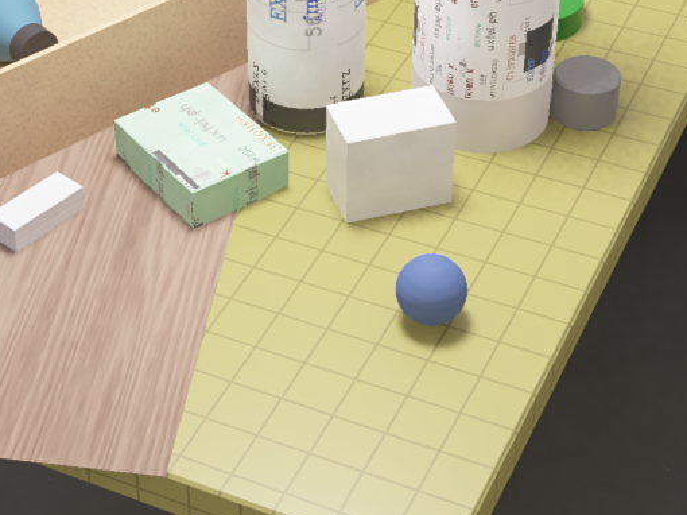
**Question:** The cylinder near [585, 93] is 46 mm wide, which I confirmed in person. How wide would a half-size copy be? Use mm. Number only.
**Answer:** 23

